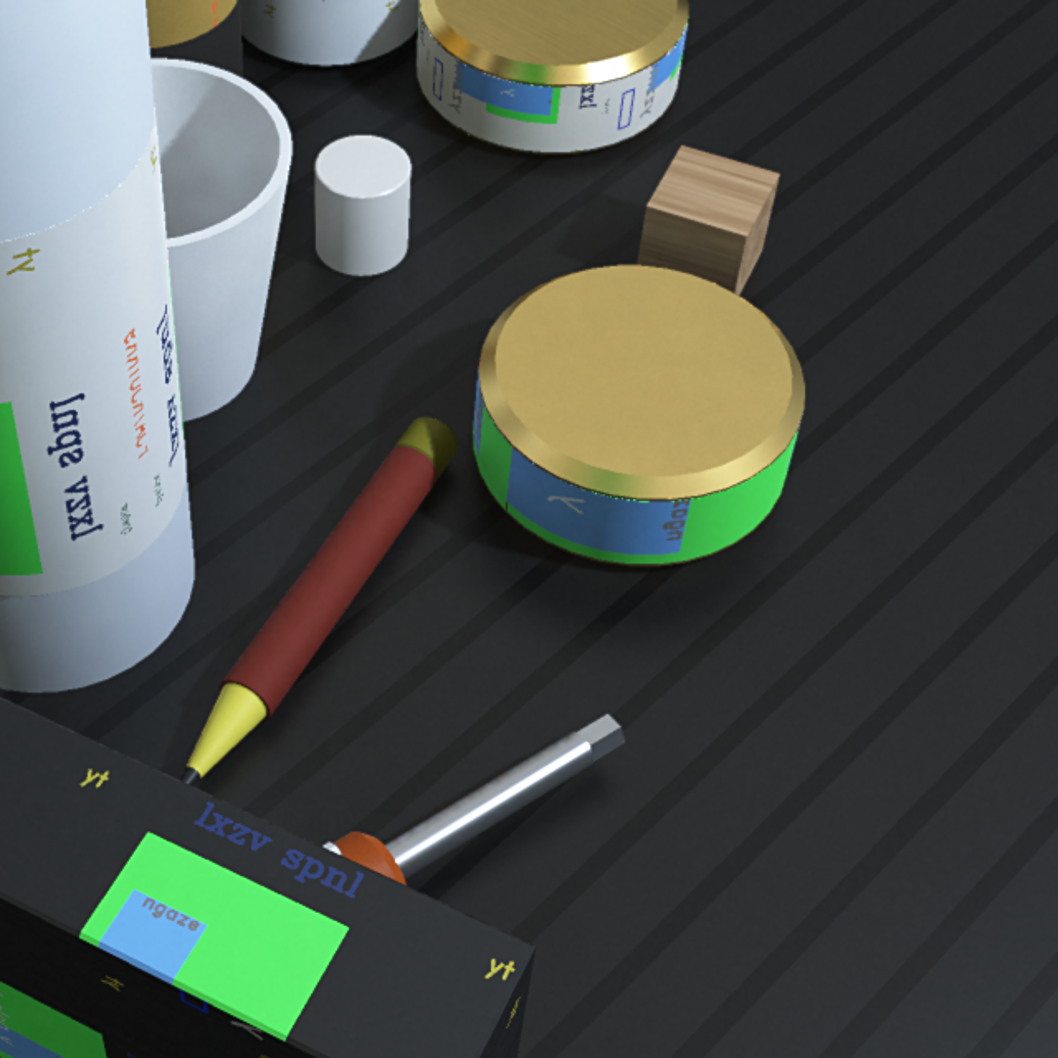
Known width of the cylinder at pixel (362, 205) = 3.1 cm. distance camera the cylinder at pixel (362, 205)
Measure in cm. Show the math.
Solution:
True size = 3.1 cm (as stated)
Edges: (316, 205), (409, 205)
Size in pixels = 409 − 316 = 93 px
Focal length ≈ 1940 px
Depth = focal length × true size ÷ size in pixels = 1940 × 3.1 ÷ 93 = 64.7 cm
